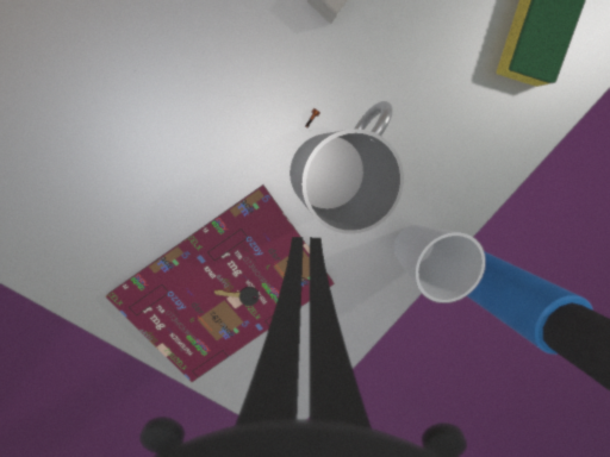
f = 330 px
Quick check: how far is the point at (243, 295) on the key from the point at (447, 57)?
0.345 metres
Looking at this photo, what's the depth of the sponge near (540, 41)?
0.339 metres
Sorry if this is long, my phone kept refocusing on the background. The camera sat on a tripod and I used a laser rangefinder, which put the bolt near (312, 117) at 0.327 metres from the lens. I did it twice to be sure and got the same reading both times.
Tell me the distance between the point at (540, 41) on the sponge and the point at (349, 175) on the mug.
0.227 metres
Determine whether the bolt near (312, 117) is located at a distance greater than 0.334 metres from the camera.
nope
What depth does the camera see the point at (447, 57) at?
0.338 metres
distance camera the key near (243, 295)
0.356 metres
